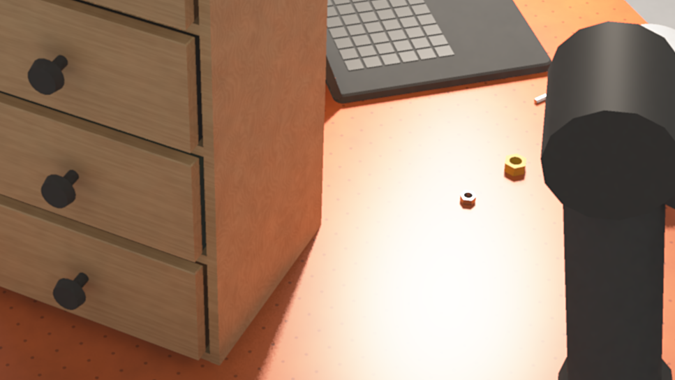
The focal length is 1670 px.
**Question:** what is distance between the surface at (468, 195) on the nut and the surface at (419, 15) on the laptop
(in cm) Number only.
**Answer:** 28

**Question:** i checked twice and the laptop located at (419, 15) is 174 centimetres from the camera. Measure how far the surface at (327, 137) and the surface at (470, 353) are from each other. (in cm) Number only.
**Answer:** 31

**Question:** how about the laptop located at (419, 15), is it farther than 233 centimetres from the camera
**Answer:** Nope.

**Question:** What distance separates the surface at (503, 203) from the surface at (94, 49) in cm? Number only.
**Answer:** 48

